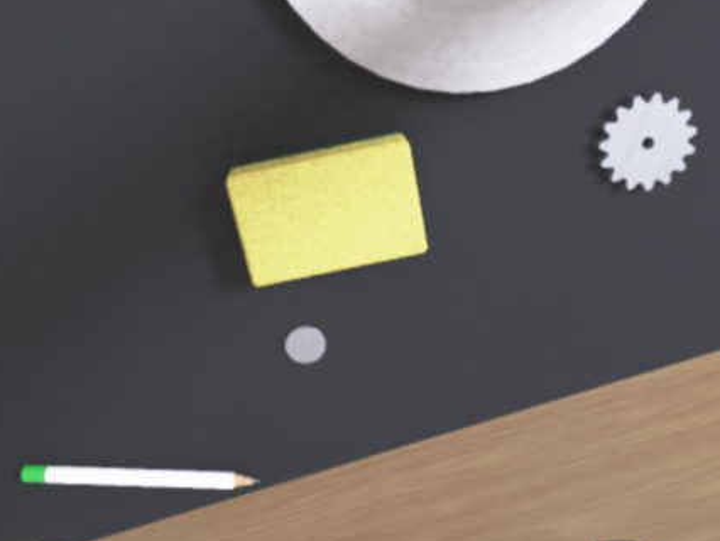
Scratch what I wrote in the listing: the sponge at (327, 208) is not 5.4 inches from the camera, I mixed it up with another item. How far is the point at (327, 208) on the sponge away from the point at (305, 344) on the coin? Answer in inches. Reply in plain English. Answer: 3.9 inches or so.
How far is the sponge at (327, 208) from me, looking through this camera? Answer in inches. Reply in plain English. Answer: About 15.2 inches from the camera.
